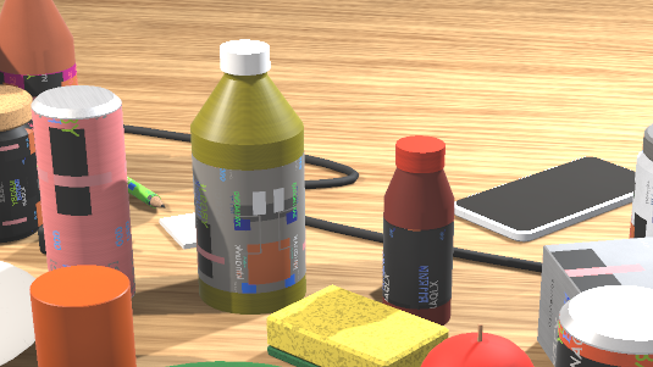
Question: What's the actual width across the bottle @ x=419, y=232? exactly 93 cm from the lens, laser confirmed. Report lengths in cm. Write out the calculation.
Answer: Depth = 93.0 cm (given)
Opposite edges: (384, 228), (453, 231)
Size in the image = sqrt((453 - 384)^2 + (231 - 228)^2) = 69 px
Focal length ≈ 1520 px
Actual size = depth * size in the image / focal length = 93.0 * 69 / 1520 = 4.2 cm
